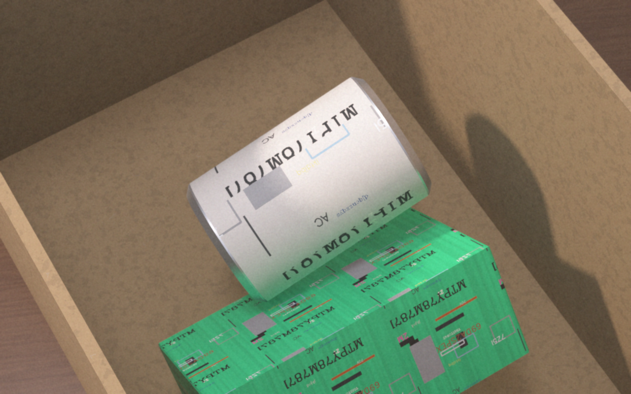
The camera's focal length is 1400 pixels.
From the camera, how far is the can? 695 mm.
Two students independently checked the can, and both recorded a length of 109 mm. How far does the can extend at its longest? 109 mm.
